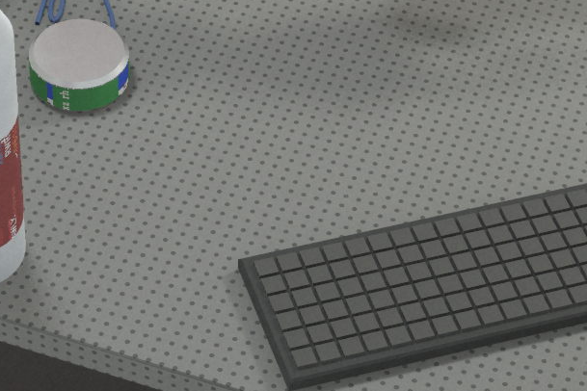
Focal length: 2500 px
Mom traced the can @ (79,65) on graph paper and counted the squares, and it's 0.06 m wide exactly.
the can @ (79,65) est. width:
0.06 m
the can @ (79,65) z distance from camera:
1.51 m
